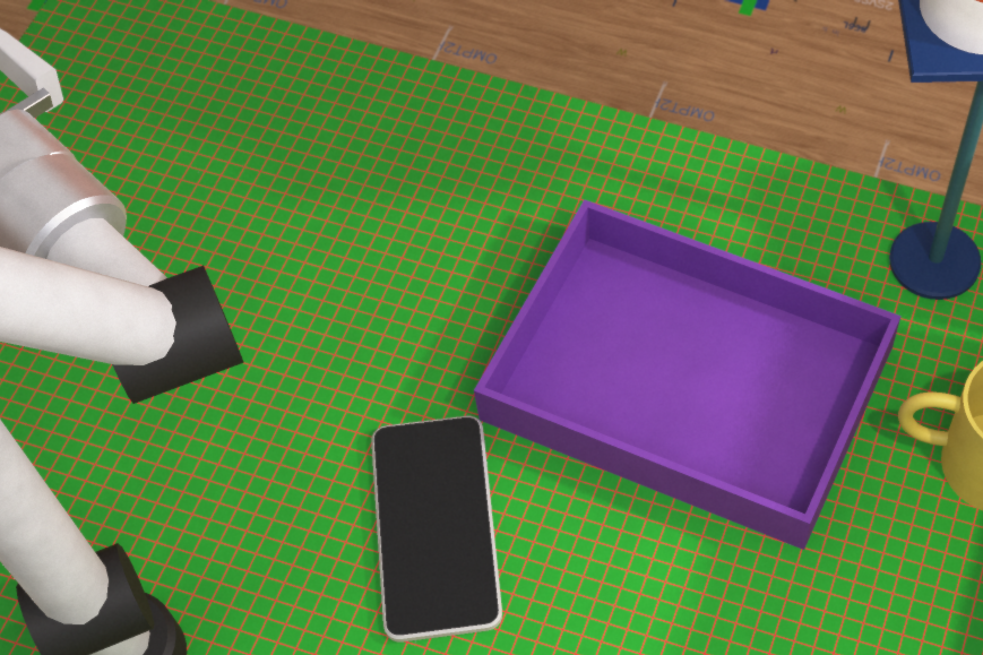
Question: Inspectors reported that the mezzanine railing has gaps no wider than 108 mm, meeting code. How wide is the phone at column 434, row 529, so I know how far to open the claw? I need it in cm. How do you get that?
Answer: Depth ≈ 103.7 cm
Endpoints: (377, 534), (492, 522)
Span in the image = √((492 - 377)² + (534 - 522)²) = 116 px
Focal length ≈ 1560 px
True span = depth × span in the image / focal length = 103.7 × 116 / 1560 = 7.7 cm
